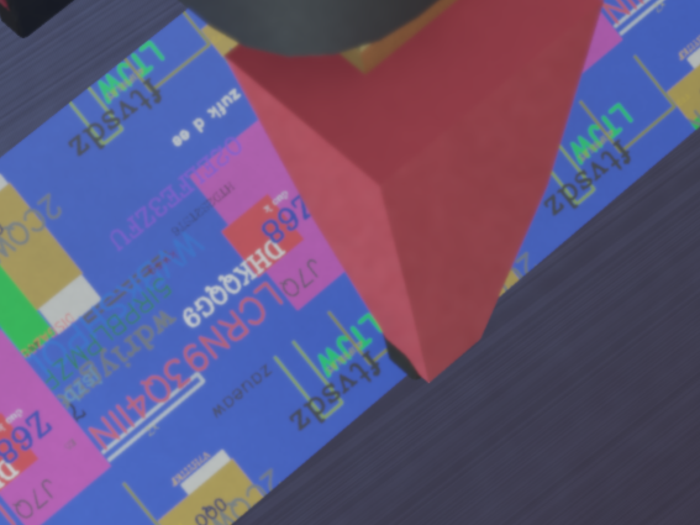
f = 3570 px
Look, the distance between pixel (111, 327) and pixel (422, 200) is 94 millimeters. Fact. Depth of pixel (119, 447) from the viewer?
564 millimeters.
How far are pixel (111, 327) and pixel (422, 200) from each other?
94 millimeters.
